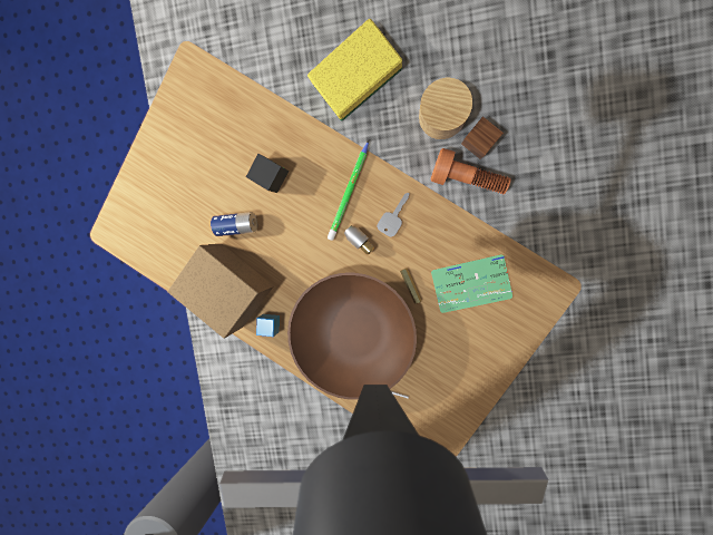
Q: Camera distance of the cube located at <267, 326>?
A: Maybe 454 millimeters.
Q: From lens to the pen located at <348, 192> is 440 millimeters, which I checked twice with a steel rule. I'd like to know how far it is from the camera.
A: Using the given value, 440 millimeters.
